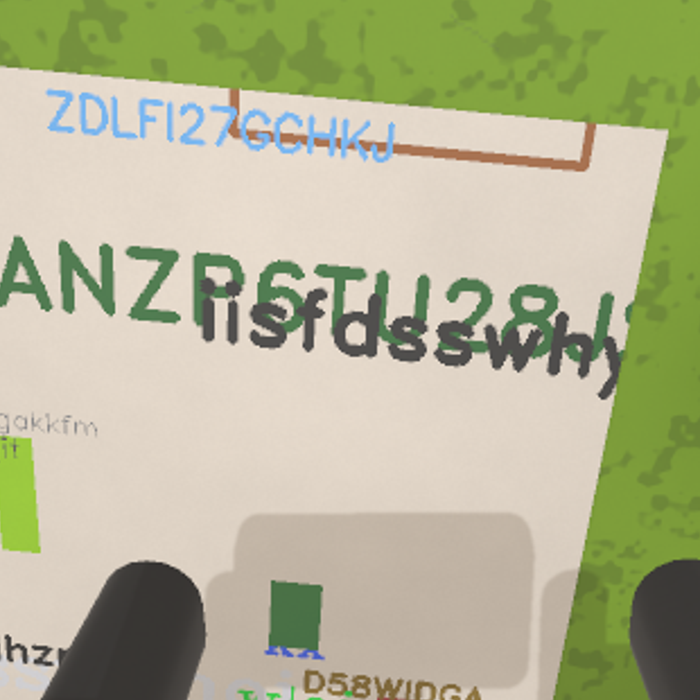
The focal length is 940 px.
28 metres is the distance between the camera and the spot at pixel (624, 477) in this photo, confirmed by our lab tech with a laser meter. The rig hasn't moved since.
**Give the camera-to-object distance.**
28 metres can't be right. It looks like about 0.202 metres.

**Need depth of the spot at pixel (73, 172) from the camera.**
0.19 metres

